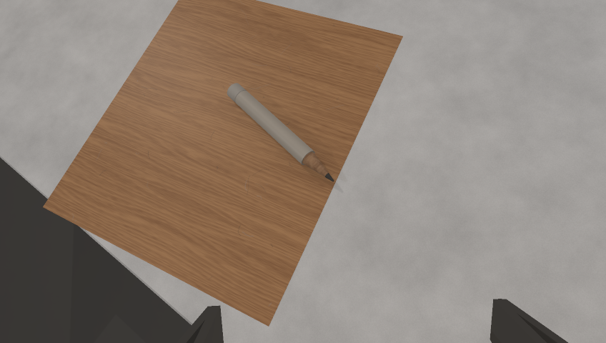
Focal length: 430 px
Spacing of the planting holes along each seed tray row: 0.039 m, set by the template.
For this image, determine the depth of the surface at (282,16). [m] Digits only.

0.476

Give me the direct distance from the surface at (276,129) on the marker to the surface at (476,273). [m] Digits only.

0.213

